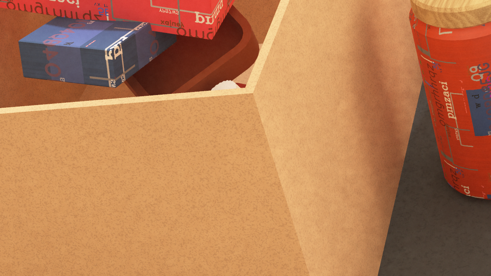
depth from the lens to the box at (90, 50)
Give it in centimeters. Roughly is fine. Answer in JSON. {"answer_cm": 89}
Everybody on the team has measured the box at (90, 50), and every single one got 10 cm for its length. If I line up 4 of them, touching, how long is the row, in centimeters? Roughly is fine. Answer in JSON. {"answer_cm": 40}
